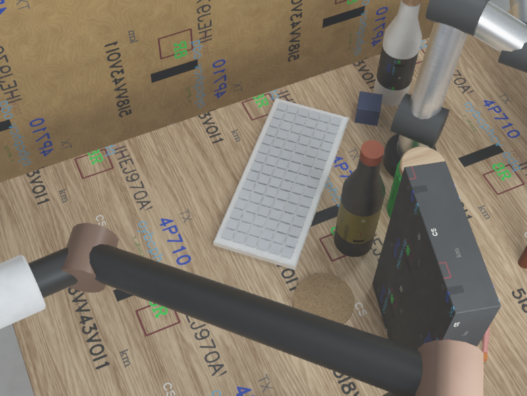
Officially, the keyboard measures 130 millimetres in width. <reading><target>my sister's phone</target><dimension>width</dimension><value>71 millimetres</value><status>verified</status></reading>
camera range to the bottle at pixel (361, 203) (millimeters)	1104
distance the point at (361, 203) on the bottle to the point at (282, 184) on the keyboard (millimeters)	202
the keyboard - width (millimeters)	130
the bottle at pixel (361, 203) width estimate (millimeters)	58
